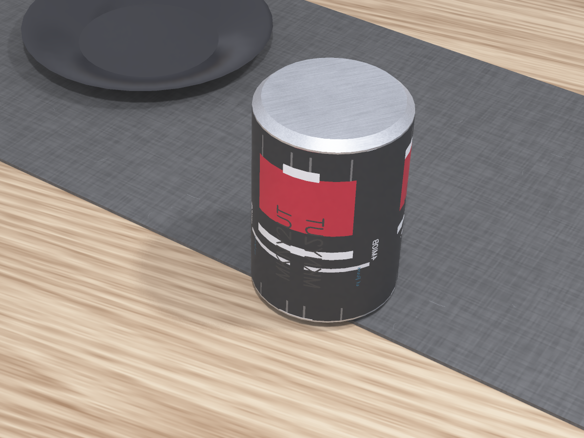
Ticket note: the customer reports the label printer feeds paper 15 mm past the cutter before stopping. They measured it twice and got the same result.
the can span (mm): 126
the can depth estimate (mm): 534
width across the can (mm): 72
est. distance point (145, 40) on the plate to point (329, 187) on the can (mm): 290
